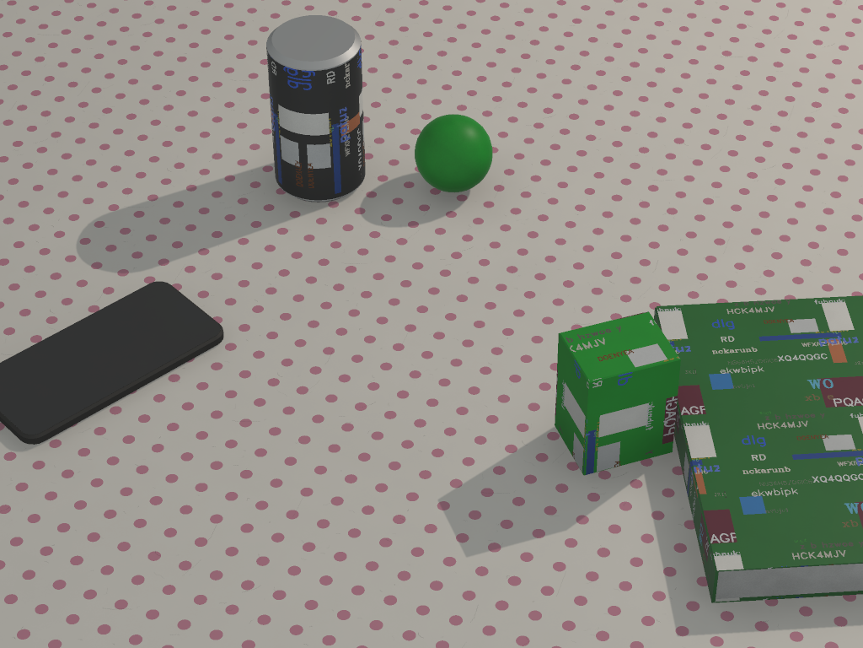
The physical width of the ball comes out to 0.06m.
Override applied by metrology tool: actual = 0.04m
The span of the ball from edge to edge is 0.04m.
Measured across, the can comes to 0.05m.
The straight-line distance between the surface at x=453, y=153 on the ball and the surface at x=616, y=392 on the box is 0.21m.
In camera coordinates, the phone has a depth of 1.03m.
